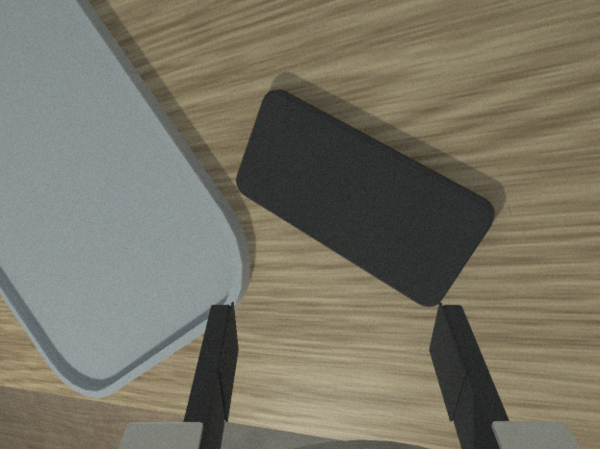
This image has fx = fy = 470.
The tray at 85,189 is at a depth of 15.2 inches.
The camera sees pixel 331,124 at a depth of 10.6 inches.
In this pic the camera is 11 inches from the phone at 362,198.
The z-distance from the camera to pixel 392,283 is 11.2 inches.
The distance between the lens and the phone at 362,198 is 11 inches.
